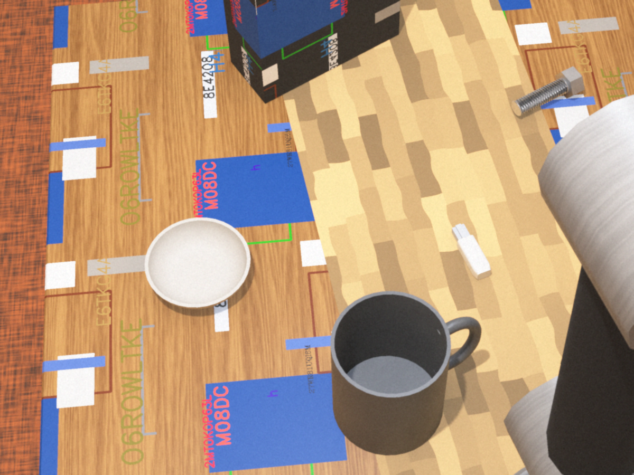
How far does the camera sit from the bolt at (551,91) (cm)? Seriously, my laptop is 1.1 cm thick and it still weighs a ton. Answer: about 122 cm
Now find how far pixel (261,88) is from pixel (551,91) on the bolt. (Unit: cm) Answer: about 27.5 cm
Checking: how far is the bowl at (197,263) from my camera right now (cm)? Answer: about 114.4 cm
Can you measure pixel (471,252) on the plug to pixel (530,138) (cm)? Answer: about 14.9 cm
